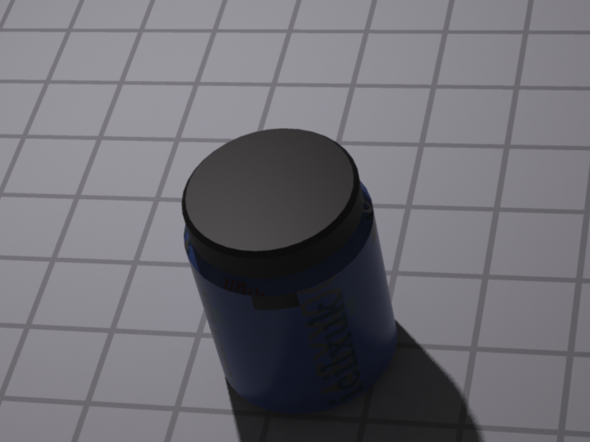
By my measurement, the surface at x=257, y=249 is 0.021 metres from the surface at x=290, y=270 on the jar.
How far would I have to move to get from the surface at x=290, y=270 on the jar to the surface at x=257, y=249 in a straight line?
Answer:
The stated value is 0.021 metres.
